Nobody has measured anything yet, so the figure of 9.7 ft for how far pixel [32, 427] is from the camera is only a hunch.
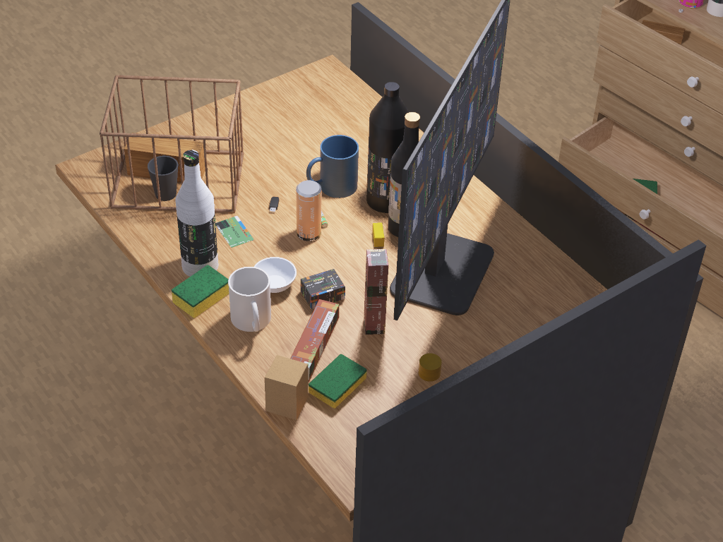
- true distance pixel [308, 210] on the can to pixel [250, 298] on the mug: 0.9 ft
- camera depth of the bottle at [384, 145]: 9.1 ft
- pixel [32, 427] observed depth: 11.1 ft
